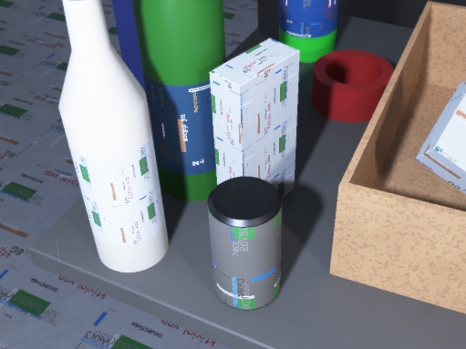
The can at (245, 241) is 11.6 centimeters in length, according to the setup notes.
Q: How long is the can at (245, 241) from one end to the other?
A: 11.6 centimeters
